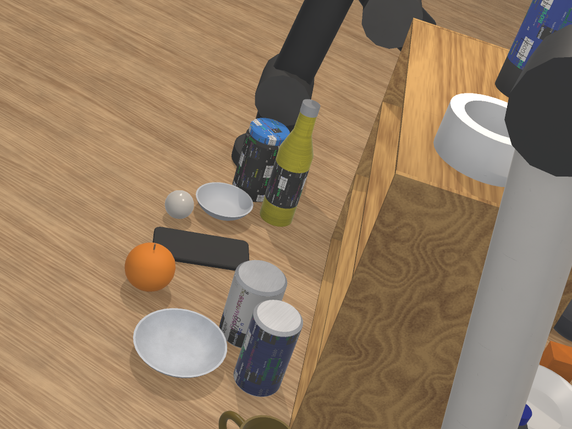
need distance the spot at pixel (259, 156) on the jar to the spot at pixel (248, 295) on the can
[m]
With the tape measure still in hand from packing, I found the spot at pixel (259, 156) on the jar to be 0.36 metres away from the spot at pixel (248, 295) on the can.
0.36
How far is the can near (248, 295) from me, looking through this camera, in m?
1.021
